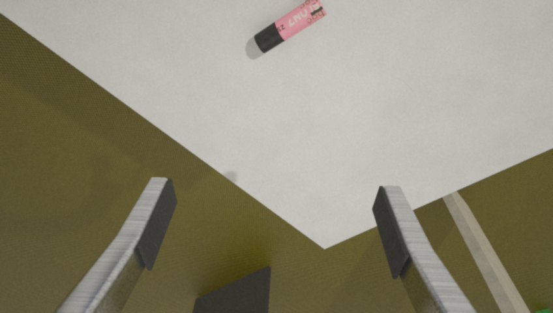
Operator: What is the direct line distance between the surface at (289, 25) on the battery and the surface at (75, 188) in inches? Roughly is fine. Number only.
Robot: 78
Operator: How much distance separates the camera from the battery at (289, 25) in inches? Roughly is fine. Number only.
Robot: 8
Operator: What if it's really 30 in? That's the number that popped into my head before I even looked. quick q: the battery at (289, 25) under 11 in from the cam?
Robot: Yes
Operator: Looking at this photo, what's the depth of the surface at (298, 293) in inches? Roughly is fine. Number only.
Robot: 97
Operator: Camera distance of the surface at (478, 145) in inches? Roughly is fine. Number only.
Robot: 11
